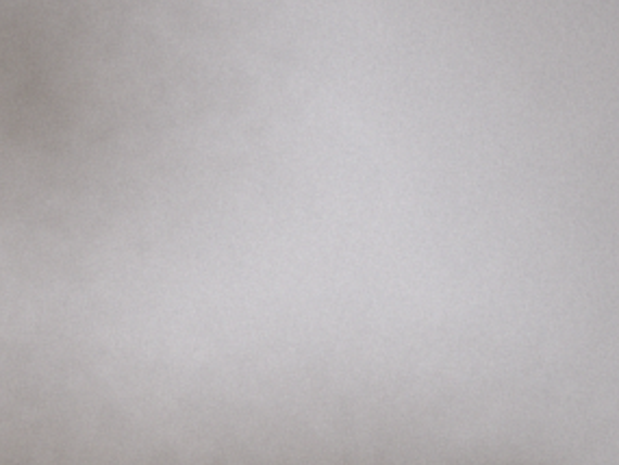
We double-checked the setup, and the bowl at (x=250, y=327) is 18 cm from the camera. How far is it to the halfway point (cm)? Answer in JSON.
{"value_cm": 9}

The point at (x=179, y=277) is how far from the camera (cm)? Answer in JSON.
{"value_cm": 17.7}

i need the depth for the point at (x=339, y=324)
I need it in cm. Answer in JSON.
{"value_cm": 18}

